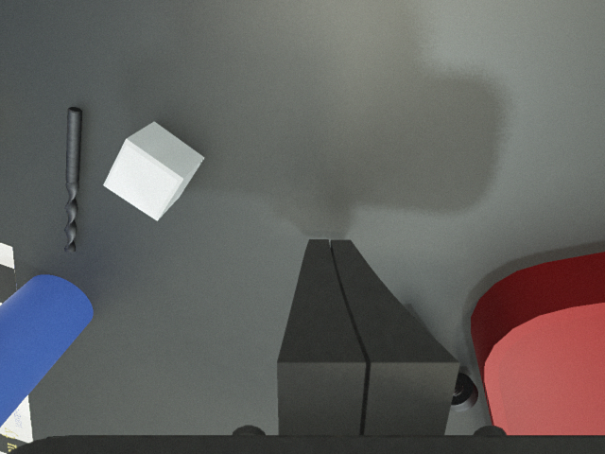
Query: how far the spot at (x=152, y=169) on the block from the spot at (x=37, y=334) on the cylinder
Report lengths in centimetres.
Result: 9.3
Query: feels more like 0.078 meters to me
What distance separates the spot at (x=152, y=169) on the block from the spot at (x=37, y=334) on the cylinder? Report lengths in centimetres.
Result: 9.3
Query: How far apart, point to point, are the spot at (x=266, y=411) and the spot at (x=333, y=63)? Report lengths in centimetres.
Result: 17.3
